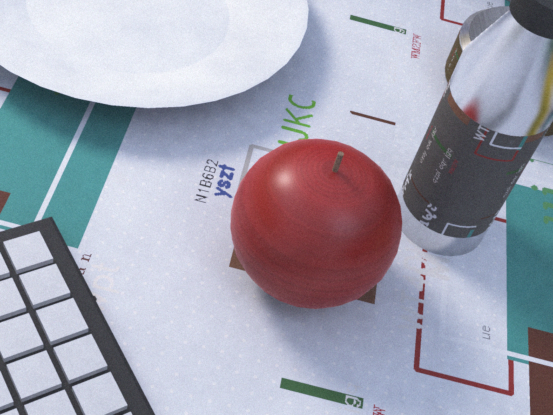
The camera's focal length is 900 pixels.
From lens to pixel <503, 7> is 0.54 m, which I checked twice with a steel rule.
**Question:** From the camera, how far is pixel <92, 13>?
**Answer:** 0.511 m

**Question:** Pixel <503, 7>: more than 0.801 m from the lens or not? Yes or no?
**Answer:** no

